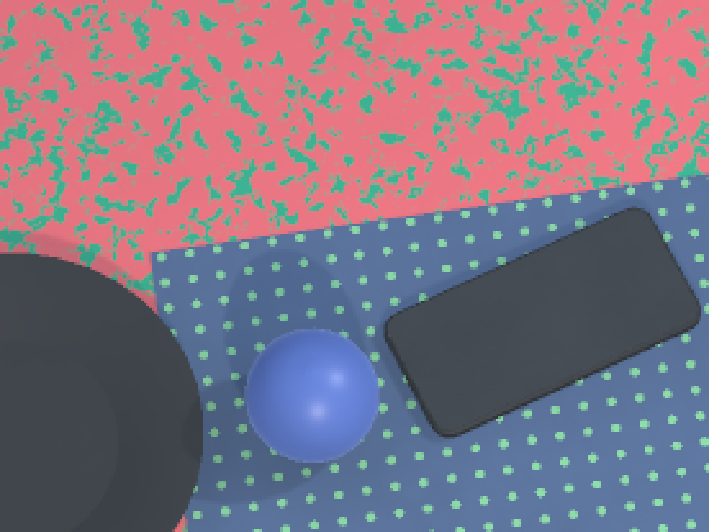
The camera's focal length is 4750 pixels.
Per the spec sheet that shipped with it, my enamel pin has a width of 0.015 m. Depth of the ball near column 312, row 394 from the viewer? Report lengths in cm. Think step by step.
Physical size ≈ 6.6 cm
Edge pixels: (245, 395), (378, 395)
Size in pixels = 378 - 245 = 133 px
Depth = focal length · physical size / size in pixels = 4750 · 6.6 / 133 = 235.7 cm
